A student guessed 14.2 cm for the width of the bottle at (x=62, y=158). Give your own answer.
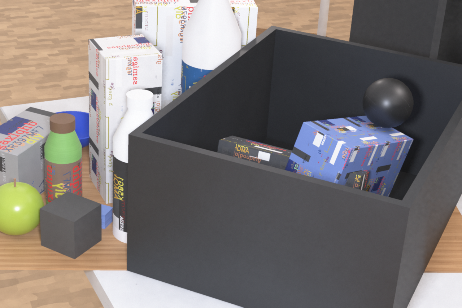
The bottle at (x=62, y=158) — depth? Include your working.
Actual span ≈ 4.3 cm
Edge pixels: (44, 158), (81, 158)
Apparent span = 81 - 44 = 37 px
Focal length ≈ 940 px
Depth = focal length · actual span / apparent span = 940 · 4.3 / 37 = 109.2 cm
